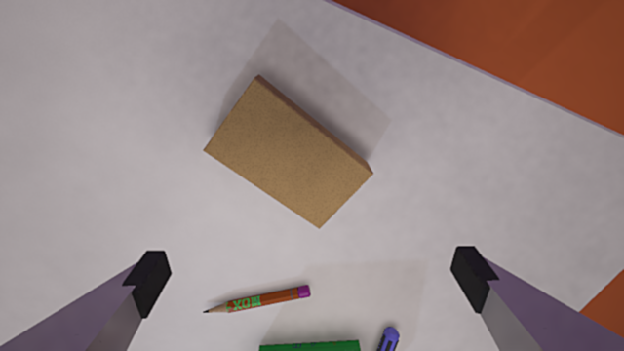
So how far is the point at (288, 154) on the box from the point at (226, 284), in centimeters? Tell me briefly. Close to 13.8 centimetres.
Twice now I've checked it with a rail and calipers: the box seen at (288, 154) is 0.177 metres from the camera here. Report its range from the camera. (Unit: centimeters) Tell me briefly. No need to estimate: it's 17.7 centimetres.
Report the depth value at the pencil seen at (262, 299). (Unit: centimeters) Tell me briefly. 24.4 centimetres.
